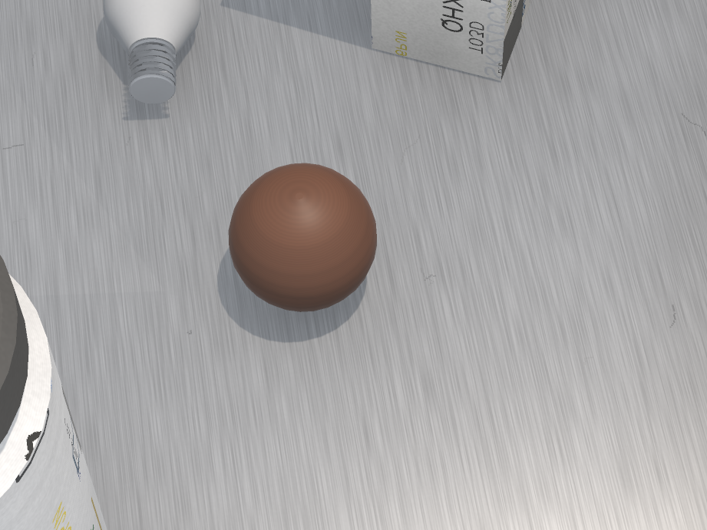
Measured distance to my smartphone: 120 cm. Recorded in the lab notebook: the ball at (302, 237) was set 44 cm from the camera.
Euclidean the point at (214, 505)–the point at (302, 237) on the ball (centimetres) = 6.3
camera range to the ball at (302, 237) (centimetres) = 44
